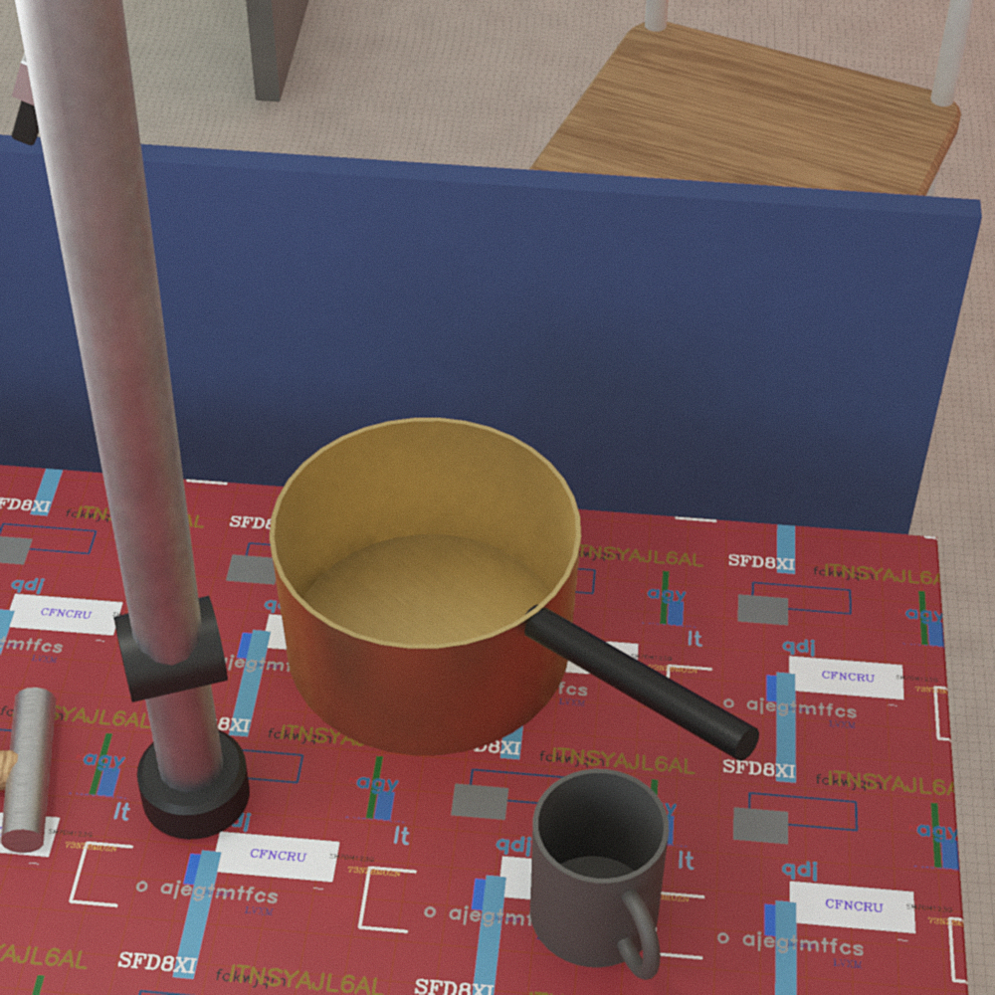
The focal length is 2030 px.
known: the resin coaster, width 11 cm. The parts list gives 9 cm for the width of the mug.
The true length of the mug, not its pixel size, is 14 cm.
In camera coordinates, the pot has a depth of 168 cm.
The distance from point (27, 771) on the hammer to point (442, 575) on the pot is 38 cm.
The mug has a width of 9 cm.
